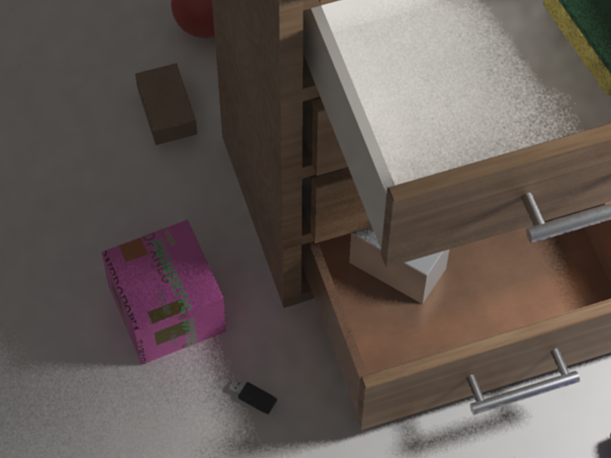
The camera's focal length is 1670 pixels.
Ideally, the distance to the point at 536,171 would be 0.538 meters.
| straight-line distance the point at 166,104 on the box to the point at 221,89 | 0.104 meters |
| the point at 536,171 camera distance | 1.156 meters |
